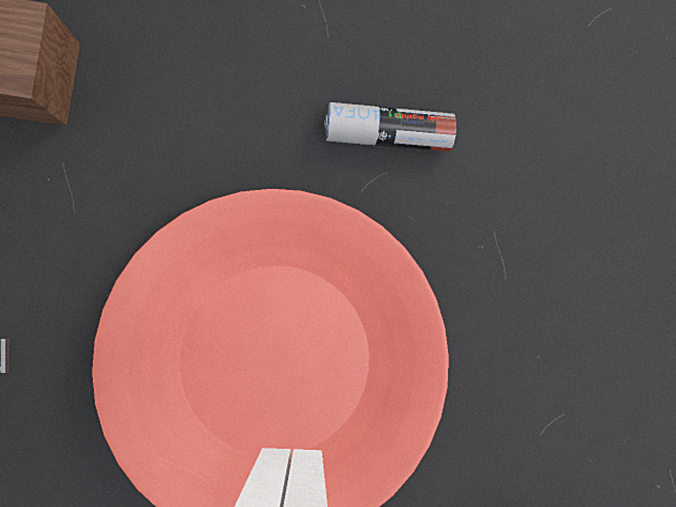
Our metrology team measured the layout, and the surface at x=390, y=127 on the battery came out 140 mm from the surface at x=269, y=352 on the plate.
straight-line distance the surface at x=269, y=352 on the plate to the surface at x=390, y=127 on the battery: 140 mm
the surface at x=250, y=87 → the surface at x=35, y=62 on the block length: 110 mm
